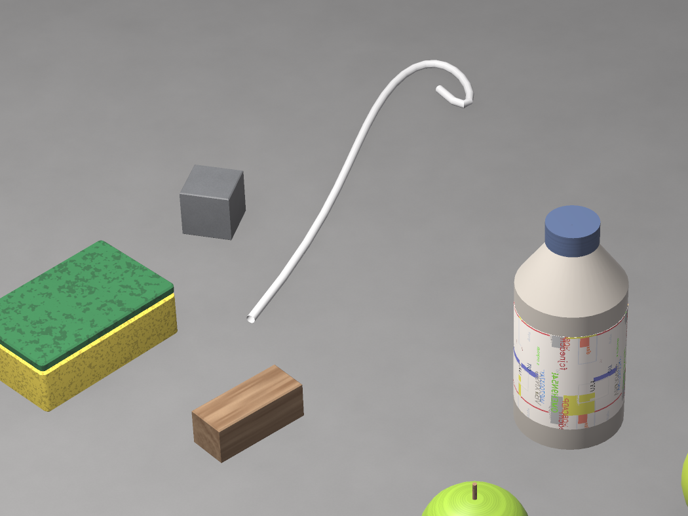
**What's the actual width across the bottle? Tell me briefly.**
Edge to edge, the bottle spans 0.06 m.

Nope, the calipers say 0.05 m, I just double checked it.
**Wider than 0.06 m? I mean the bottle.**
Nope.

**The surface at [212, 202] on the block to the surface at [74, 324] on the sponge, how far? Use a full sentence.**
The 3D distance between the surface at [212, 202] on the block and the surface at [74, 324] on the sponge comes to 0.12 m.

